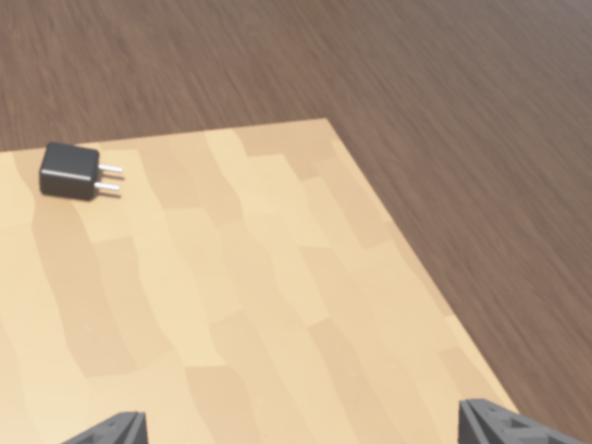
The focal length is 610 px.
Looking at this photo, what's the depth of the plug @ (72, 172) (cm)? 44.6
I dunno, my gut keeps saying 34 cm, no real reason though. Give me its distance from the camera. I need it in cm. 44.6
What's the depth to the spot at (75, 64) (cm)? 156
